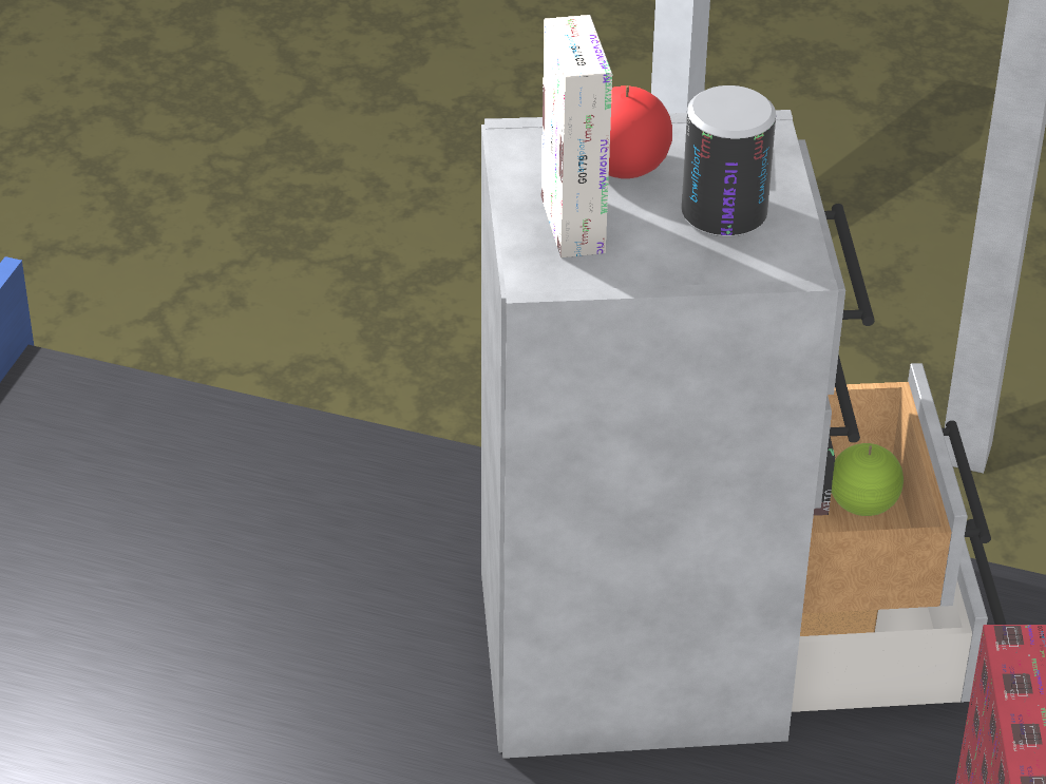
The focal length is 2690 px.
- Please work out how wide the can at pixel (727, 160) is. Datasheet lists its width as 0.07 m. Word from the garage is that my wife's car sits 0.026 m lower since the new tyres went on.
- 0.07 m
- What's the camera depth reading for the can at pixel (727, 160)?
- ~2.16 m
